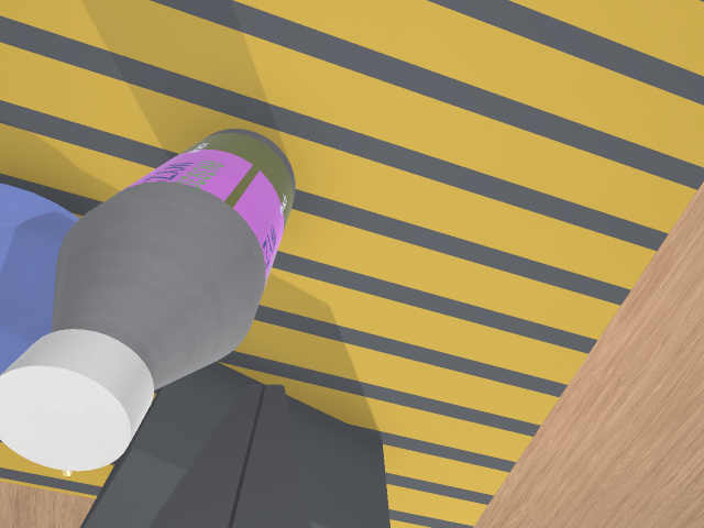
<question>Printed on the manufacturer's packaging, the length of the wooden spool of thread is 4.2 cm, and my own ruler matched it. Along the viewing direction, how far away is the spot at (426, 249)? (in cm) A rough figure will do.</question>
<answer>approximately 28 cm</answer>
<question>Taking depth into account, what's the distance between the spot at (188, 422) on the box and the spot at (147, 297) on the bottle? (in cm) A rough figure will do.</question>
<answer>approximately 18 cm</answer>
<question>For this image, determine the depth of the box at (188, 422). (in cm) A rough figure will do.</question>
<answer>approximately 27 cm</answer>
